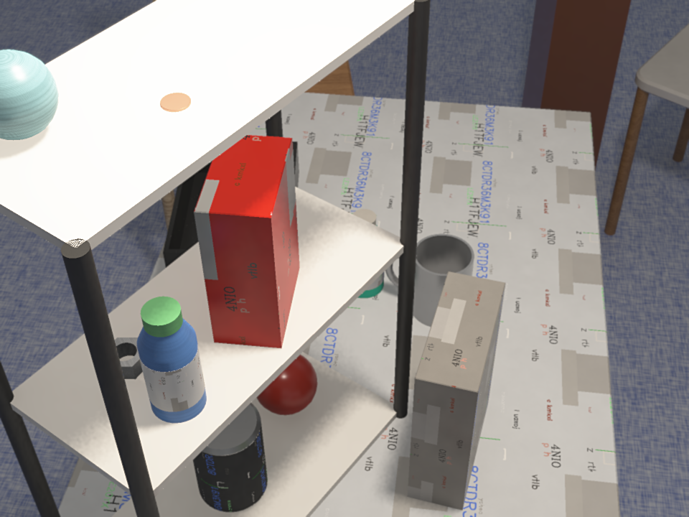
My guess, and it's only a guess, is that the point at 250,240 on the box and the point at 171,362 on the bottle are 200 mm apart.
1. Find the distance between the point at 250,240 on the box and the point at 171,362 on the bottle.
111 mm
